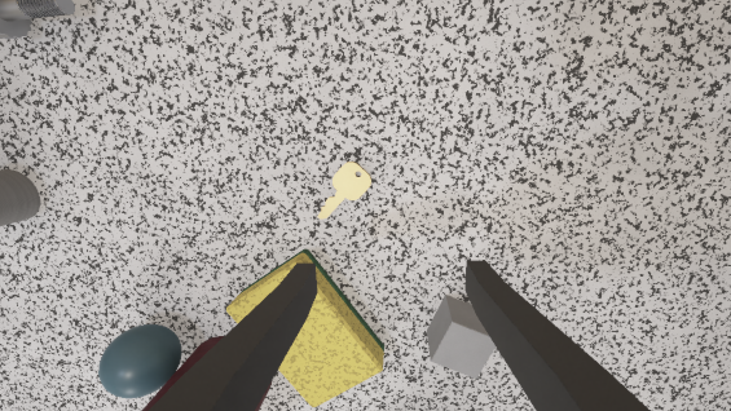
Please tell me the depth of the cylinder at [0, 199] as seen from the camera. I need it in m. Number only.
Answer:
0.219
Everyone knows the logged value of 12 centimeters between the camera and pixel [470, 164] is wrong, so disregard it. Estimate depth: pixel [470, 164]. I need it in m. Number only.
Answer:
0.203
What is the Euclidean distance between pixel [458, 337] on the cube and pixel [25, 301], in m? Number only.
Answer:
0.327
